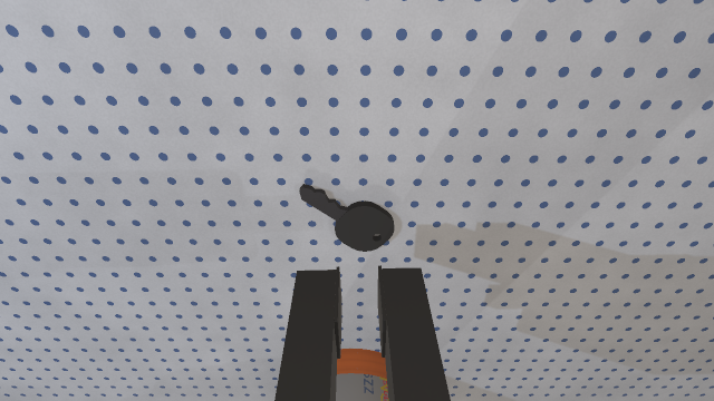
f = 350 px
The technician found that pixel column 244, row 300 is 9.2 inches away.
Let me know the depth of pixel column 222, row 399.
approx. 12.3 inches
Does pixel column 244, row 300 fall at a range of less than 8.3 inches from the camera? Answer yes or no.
no
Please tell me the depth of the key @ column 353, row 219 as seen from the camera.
approx. 7.4 inches
